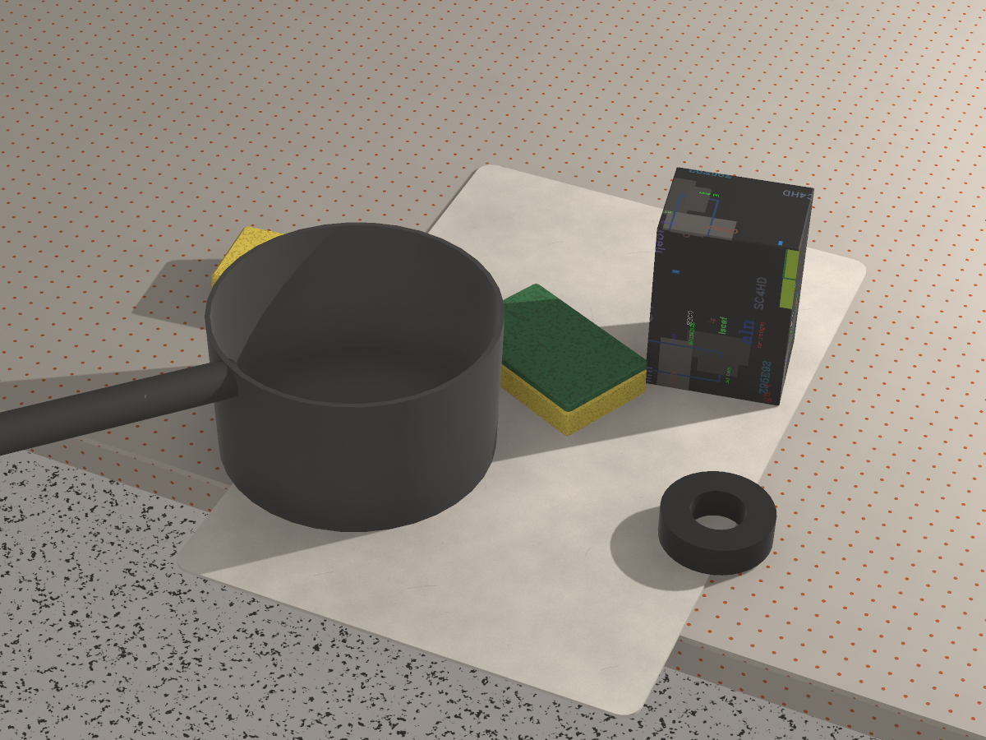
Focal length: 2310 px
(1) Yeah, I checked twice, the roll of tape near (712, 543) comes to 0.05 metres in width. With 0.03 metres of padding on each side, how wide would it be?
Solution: 0.11 metres
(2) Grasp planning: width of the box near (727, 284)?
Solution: 0.07 metres
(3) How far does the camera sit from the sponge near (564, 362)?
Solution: 1.08 metres
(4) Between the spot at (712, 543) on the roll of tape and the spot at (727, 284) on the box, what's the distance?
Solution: 0.13 metres
